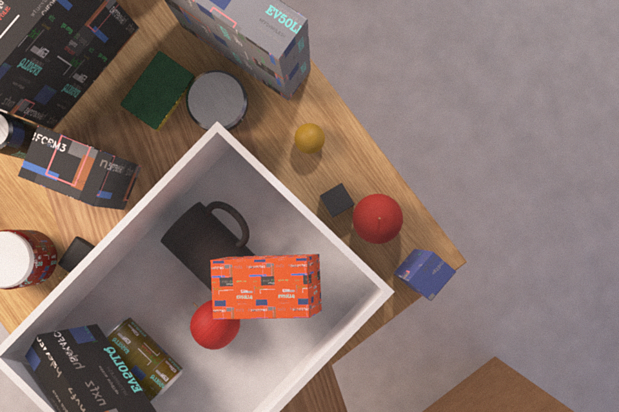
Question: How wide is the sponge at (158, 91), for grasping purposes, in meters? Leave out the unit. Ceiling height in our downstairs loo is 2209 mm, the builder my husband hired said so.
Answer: 0.065

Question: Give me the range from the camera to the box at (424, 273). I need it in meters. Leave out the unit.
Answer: 1.019

